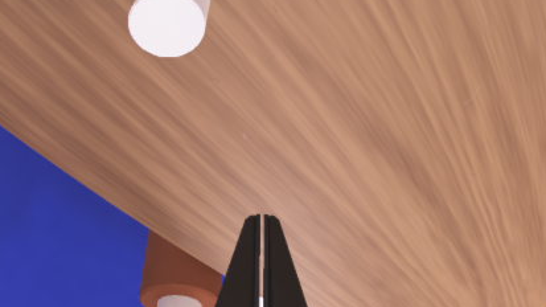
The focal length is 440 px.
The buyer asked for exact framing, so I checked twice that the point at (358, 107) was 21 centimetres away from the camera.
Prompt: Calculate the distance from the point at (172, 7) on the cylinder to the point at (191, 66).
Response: The direct distance between the point at (172, 7) on the cylinder and the point at (191, 66) works out to 5.8 centimetres.

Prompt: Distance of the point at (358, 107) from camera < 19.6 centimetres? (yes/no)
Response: no

